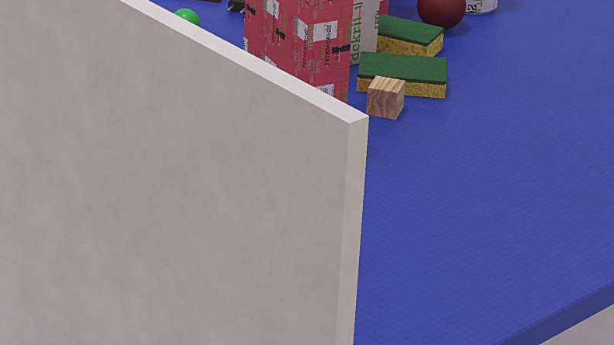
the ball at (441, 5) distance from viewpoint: 192 cm.
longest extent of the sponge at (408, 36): 8 cm.
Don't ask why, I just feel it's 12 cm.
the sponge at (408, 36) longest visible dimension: 8 cm.
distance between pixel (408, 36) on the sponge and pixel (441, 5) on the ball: 9 cm.
